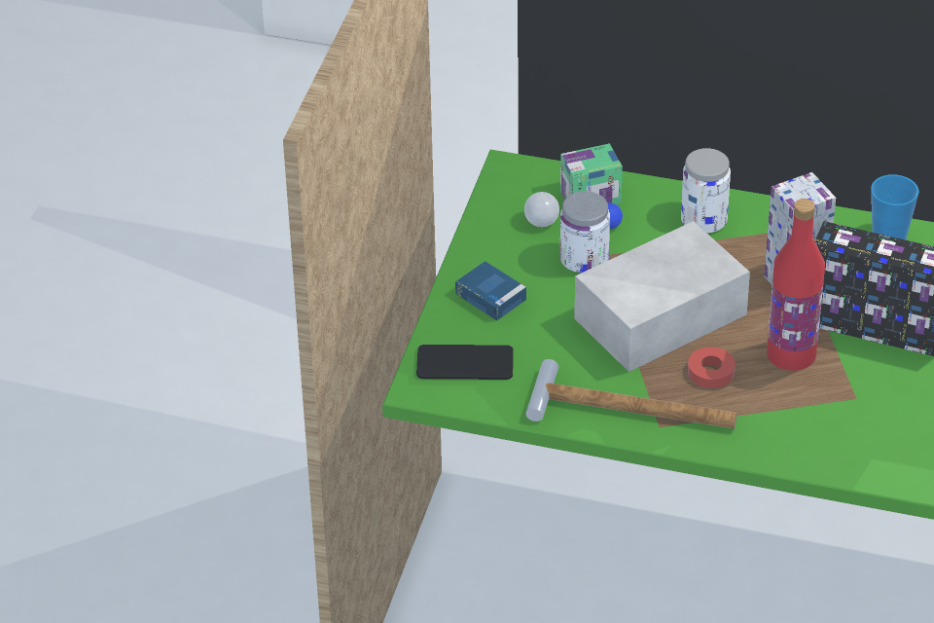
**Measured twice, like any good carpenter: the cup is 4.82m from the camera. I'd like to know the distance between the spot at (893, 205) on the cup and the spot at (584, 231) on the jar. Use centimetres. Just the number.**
54

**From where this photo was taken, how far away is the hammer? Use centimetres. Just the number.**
461

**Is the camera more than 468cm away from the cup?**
Yep.

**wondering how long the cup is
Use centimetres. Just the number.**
11

